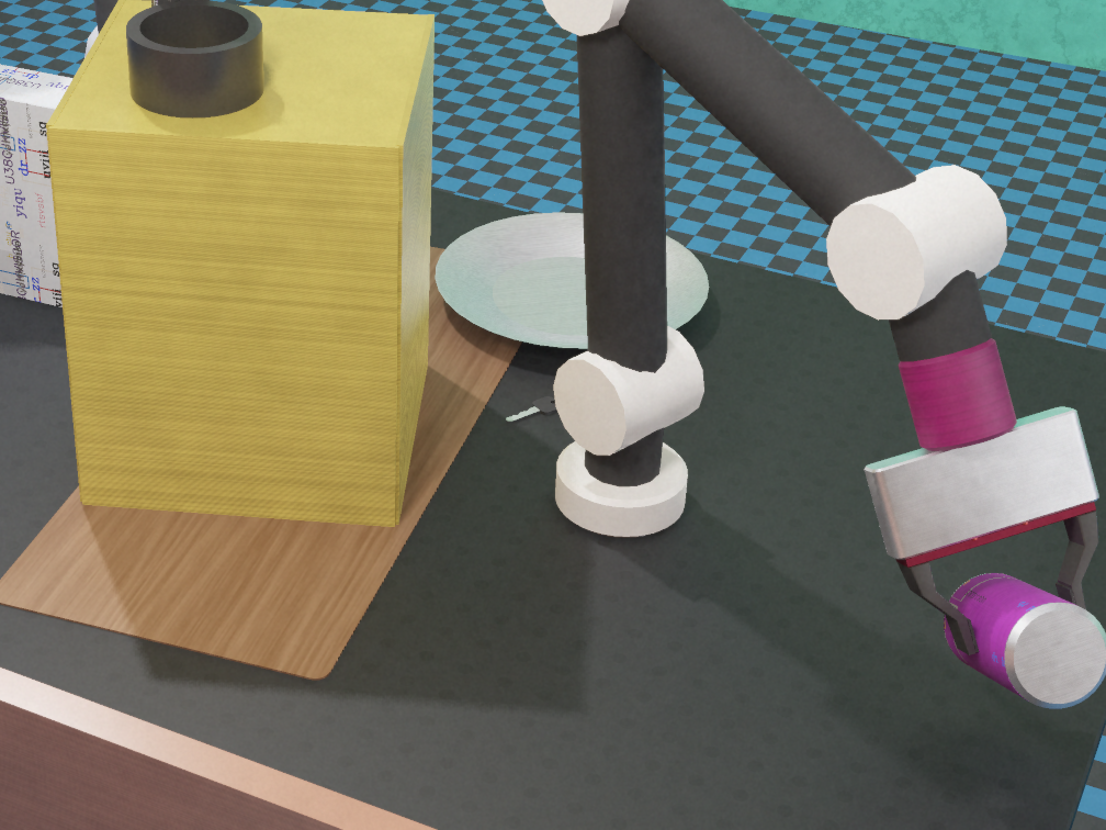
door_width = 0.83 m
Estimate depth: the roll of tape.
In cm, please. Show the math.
Real size: about 9.2 cm
Edges: (129, 61), (263, 57)
Size in the image = sqrt((263 - 129)^2 + (61 - 57)^2) = 134 px
Focal length: about 2070 px
Distance from the camera = focal length * real size / size in the image = 2070 * 9.2 / 134 = 142.1 cm
